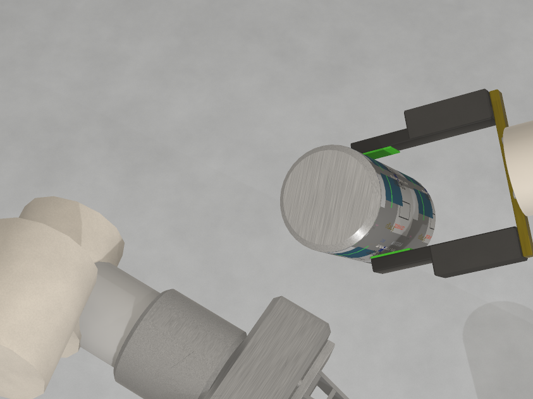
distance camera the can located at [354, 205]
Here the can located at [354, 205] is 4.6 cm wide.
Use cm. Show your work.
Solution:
Actual span = 4.6 cm (as stated)
Edges: (345, 257), (370, 158)
Span in the image = √((370 − 345)² + (257 − 158)²) = 102 px
Focal length ≈ 1110 px
Depth = focal length × actual span / span in the image = 1110 × 4.6 / 102 = 50.1 cm
